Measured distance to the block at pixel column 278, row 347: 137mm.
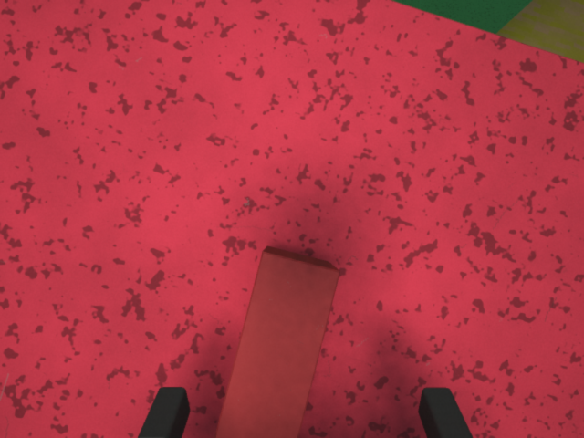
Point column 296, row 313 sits 137mm from the camera.
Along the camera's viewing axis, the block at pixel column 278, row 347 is 137mm out.
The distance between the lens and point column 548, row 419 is 178mm.
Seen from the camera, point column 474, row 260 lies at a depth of 179mm.
